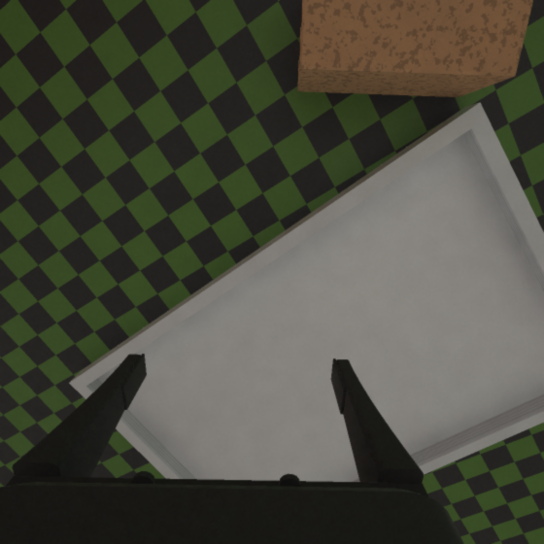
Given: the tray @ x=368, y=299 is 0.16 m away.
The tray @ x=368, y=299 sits 0.16 m from the camera.
